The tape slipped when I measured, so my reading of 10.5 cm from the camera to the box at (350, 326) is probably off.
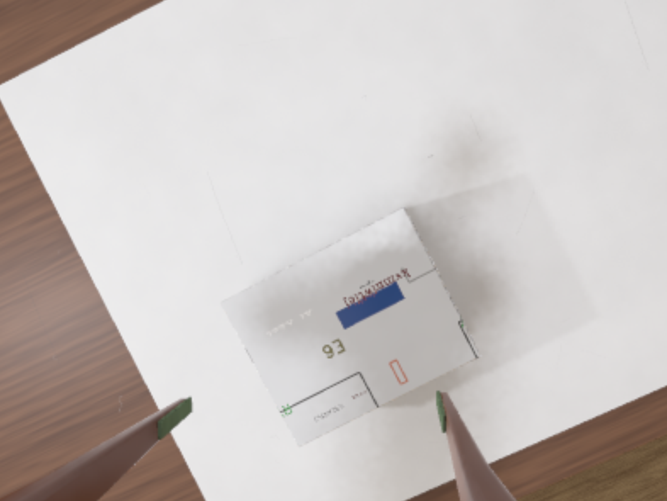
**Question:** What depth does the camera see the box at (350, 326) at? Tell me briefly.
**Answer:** Along the camera's viewing axis, the box at (350, 326) is 26.7 cm out.

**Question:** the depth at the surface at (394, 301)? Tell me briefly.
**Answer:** Seen from the camera, the surface at (394, 301) lies at a depth of 26.1 cm.

